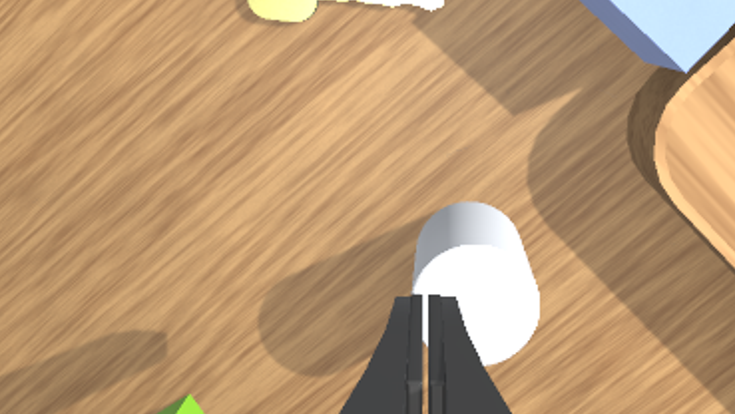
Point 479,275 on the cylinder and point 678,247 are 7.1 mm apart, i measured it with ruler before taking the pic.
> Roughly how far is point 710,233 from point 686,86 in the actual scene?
3.7 centimeters
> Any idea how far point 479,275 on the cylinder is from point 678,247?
That 7.1 mm doesn't fit this picture. I'd estimate 7.1 centimeters.
